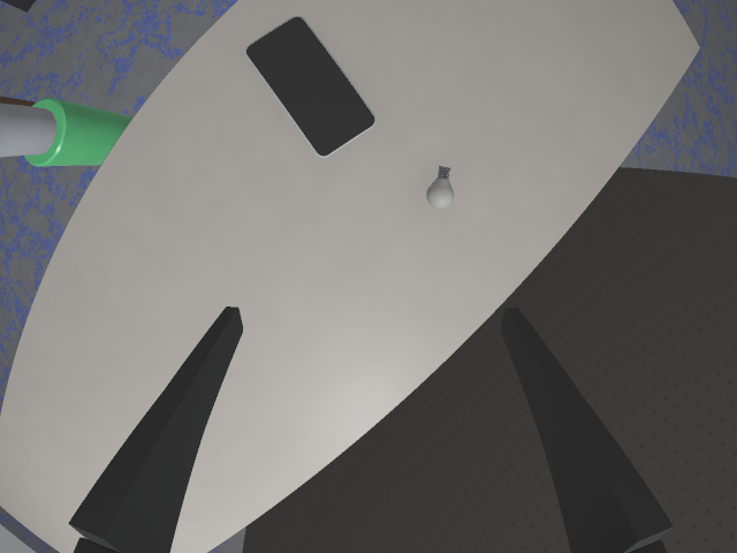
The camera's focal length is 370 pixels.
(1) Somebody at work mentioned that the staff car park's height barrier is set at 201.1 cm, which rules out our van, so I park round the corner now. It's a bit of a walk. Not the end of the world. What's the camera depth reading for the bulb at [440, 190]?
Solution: 38.1 cm.
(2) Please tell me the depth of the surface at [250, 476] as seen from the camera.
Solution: Approximately 49.2 cm.
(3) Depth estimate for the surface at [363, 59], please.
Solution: Depth: 35.9 cm.
